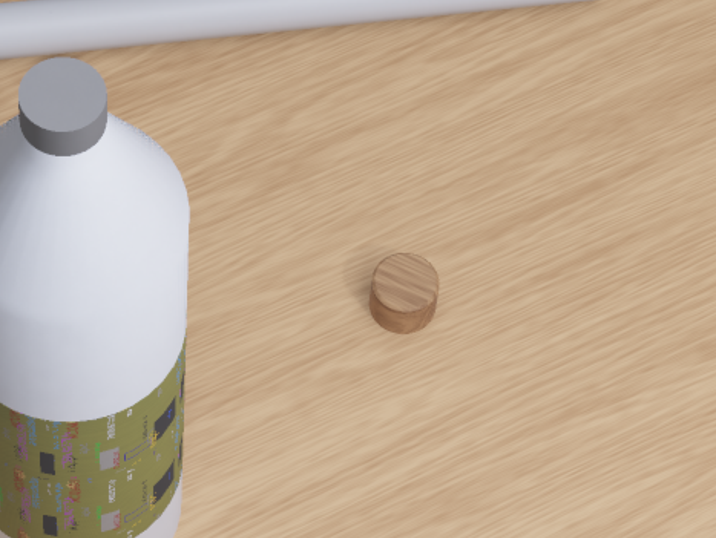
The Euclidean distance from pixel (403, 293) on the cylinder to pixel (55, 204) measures 31 cm.
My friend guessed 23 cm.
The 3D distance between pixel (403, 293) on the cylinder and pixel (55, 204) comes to 31 cm.
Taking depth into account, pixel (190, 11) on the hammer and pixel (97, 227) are 35 cm apart.
